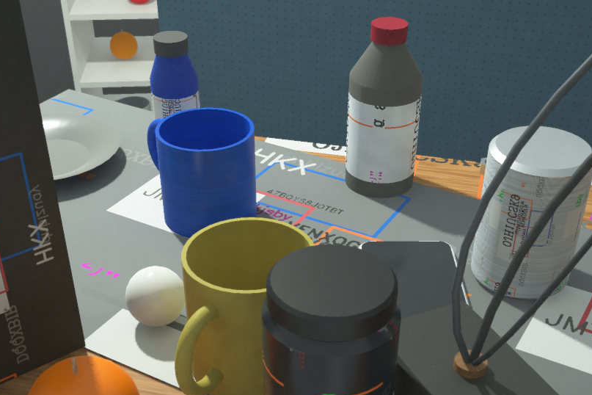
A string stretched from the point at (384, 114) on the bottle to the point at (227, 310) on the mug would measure 28.4 cm.
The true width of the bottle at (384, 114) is 6 cm.
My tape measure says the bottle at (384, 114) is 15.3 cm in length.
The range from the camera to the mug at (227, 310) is 49.9 cm.
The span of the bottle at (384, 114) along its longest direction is 15.3 cm.
